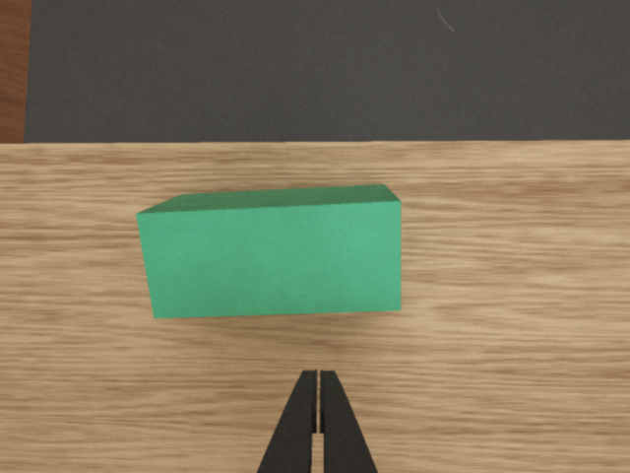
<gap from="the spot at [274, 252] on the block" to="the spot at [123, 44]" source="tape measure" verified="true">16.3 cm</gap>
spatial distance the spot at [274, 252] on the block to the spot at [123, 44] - 16.3 cm
